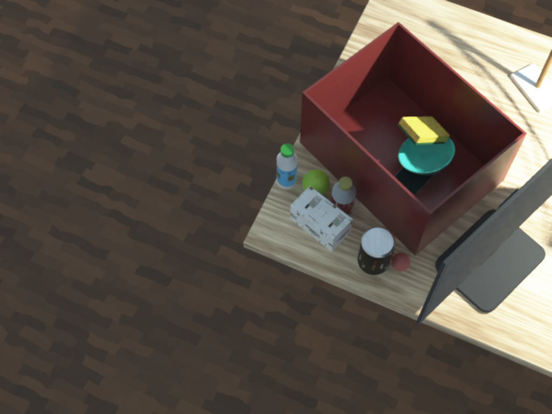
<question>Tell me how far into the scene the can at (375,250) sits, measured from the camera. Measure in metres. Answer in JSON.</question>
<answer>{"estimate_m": 1.9}</answer>
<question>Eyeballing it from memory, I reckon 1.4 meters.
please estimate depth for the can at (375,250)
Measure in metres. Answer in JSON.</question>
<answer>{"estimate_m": 1.9}</answer>
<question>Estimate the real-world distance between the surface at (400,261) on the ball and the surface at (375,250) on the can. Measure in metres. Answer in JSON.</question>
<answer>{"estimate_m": 0.1}</answer>
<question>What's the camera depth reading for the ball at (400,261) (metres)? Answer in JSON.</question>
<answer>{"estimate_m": 2}</answer>
